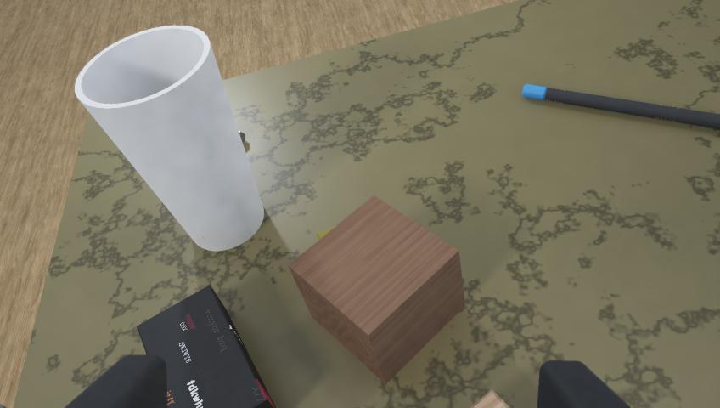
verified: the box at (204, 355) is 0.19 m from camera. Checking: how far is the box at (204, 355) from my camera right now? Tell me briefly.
According to the information above, 0.19 m.
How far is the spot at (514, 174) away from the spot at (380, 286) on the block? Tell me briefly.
0.093 m
